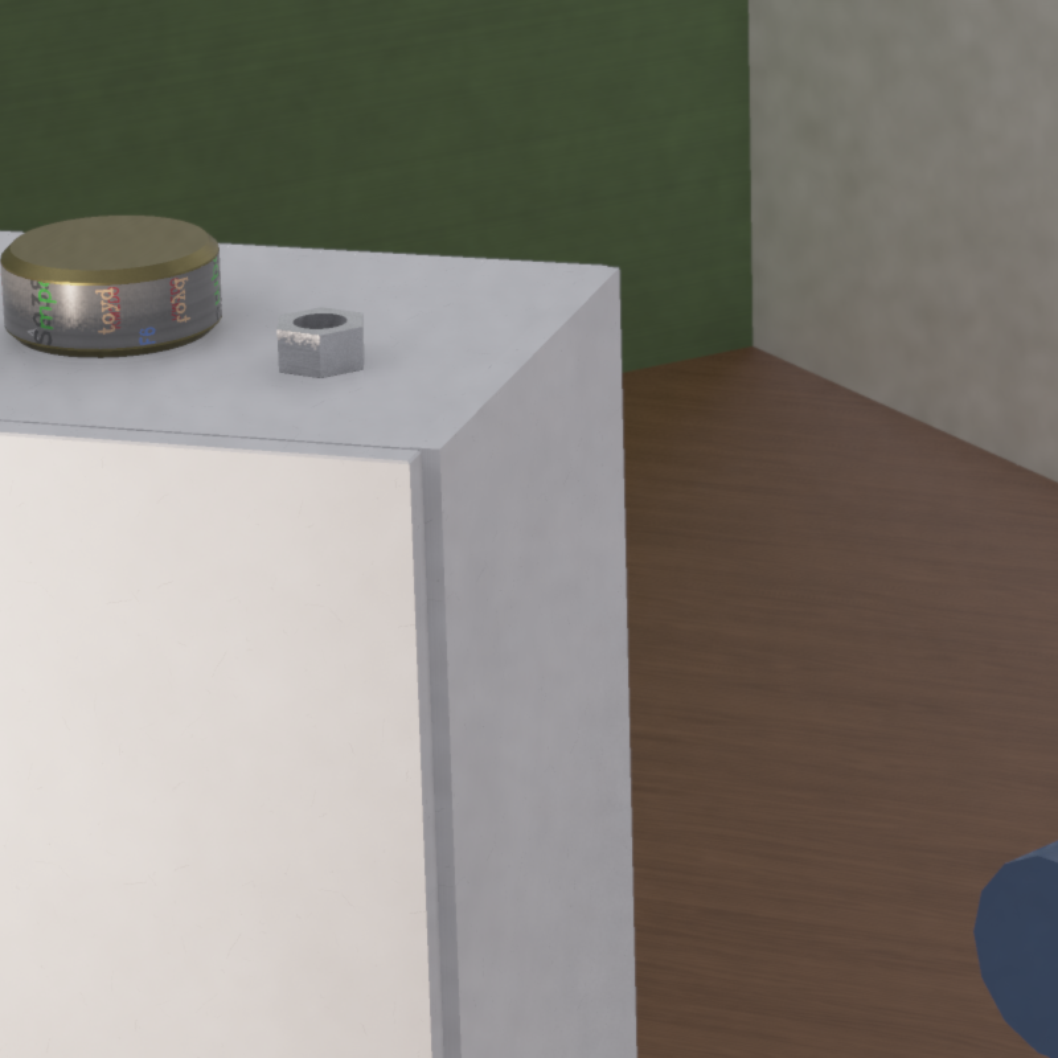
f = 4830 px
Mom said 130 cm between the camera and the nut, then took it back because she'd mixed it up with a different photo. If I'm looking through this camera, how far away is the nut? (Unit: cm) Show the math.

Physical size ≈ 3.2 cm
Opposite edges: (278, 344), (363, 340)
Size in the image = sqrt((363 - 278)^2 + (344 - 340)^2) = 85 px
Depth = focal length * physical size / size in the image = 4830 * 3.2 / 85 = 181.8 cm
